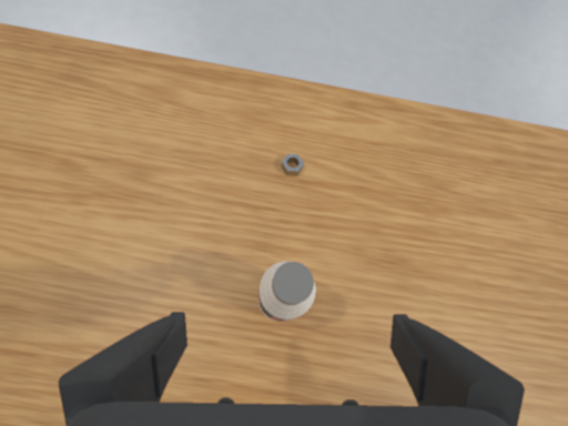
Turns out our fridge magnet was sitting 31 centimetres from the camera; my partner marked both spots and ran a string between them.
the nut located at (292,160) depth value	38.2 centimetres.
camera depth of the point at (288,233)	34.9 centimetres.
